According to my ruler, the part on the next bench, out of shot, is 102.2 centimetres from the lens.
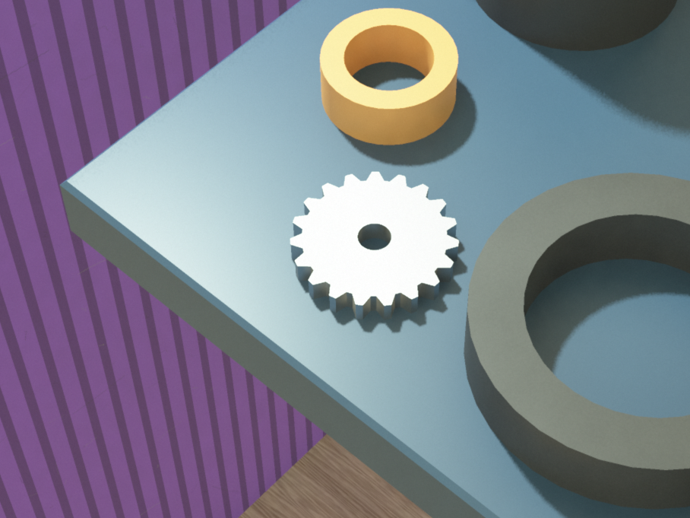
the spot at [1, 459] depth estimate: 96.3 centimetres
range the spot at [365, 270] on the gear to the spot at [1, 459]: 50.2 centimetres
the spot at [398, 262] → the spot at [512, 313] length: 4.9 centimetres
